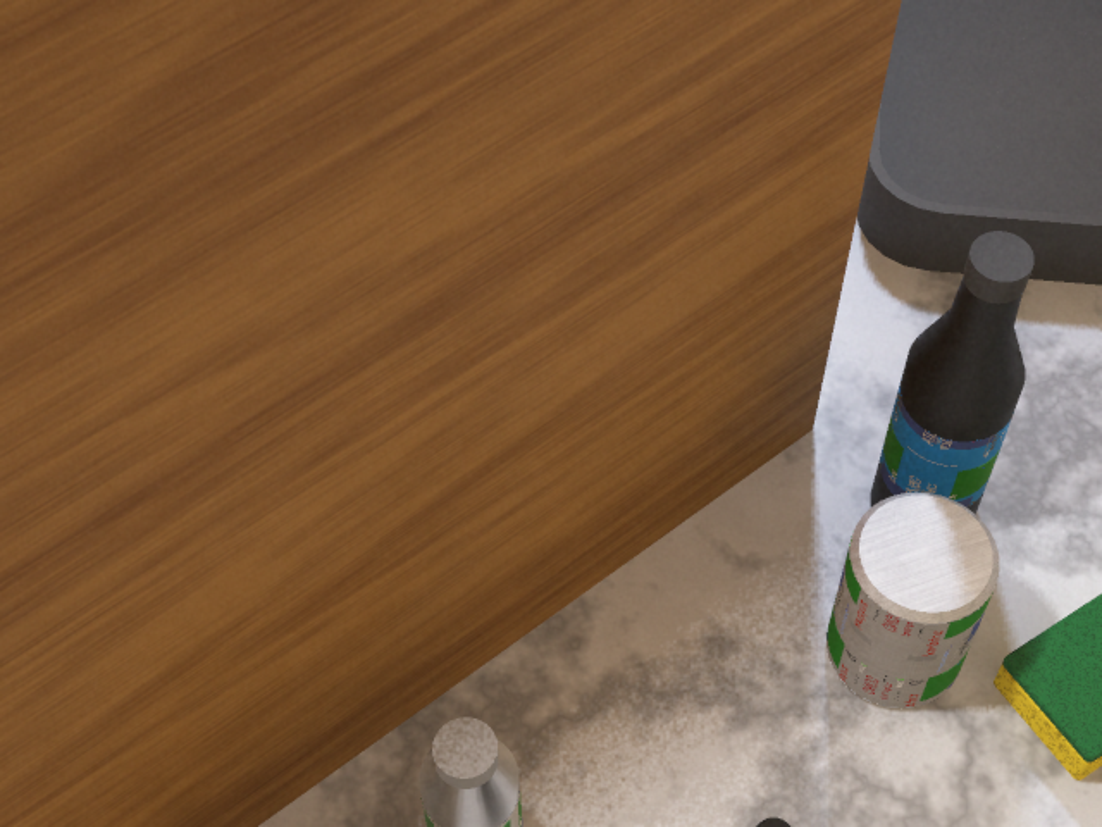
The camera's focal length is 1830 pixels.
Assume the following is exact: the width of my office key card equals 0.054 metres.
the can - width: 0.071 metres
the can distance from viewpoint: 0.895 metres
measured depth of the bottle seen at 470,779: 0.835 metres
